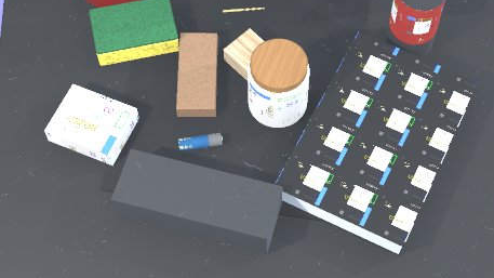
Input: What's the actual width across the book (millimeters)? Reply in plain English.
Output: 160 millimeters wide.
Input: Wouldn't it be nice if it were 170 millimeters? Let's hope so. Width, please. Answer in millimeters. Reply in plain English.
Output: That'd be about 160 millimeters.
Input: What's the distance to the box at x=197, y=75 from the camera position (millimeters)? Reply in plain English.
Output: About 1204 millimeters.
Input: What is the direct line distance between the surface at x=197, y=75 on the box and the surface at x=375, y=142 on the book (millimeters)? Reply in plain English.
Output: Close to 231 millimeters.
